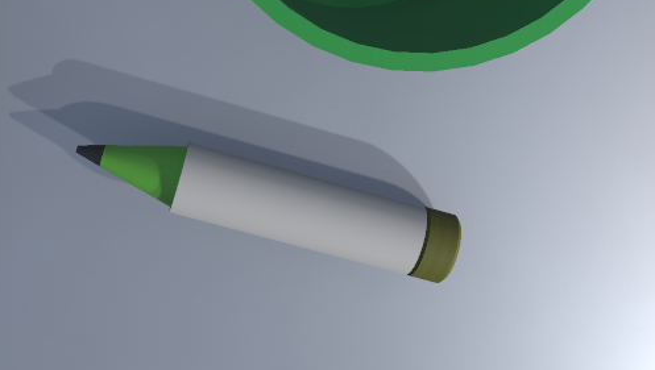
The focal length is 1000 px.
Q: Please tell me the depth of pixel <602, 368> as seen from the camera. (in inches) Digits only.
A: 10.9
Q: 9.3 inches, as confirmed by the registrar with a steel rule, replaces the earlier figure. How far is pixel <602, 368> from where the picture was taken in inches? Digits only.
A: 9.3
